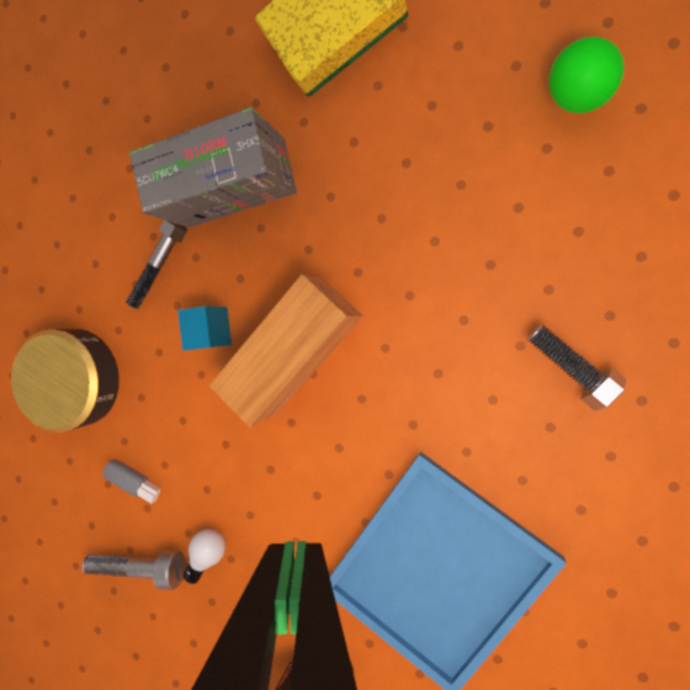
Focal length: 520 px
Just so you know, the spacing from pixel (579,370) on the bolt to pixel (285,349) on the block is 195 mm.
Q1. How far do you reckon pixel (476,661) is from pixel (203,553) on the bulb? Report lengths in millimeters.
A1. About 217 mm

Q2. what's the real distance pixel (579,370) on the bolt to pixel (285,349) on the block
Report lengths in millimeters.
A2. 195 mm

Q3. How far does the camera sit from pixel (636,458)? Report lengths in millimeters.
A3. About 349 mm

